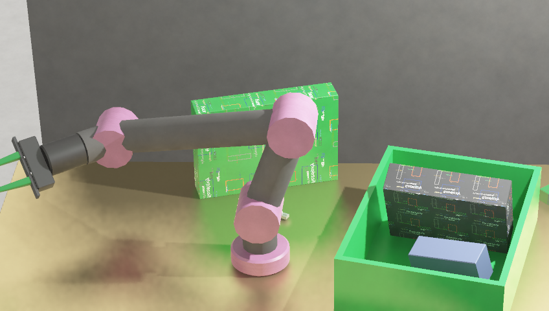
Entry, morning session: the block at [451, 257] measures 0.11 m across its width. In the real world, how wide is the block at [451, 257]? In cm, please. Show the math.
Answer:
True size ≈ 11.0 cm, as given
There's nothing to calculate: the width is 11.0 cm.
